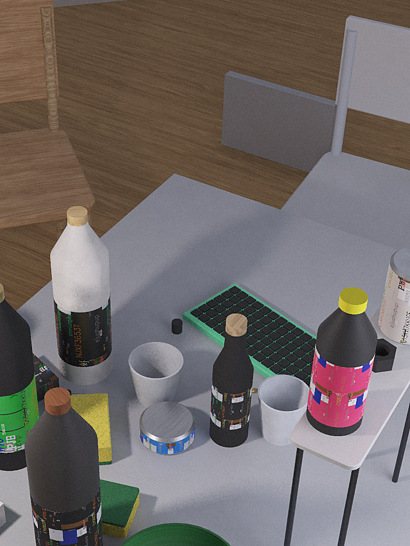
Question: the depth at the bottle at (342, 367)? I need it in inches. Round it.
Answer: Depth: 42 in.

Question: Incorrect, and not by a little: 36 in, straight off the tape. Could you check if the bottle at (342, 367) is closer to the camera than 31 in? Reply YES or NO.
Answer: NO

